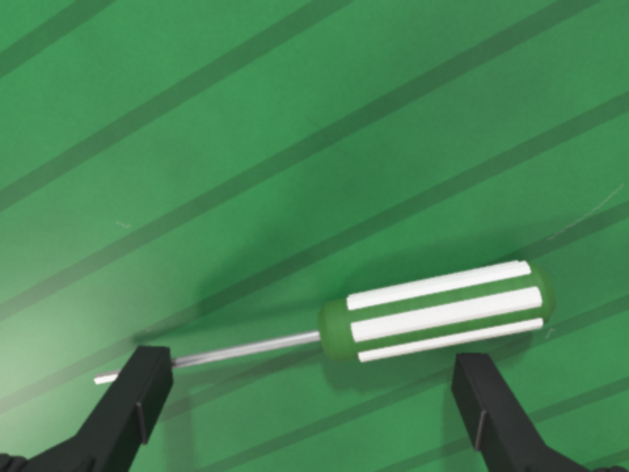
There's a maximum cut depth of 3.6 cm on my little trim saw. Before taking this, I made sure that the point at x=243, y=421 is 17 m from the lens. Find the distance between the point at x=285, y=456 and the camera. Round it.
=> approximately 17 cm
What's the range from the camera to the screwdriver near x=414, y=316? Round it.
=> approximately 13 cm
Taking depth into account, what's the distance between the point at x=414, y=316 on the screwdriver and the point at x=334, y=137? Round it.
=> approximately 5 cm
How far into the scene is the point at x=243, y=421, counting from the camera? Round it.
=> It looks closer to 17 cm, so I'd double-check that 17 m.
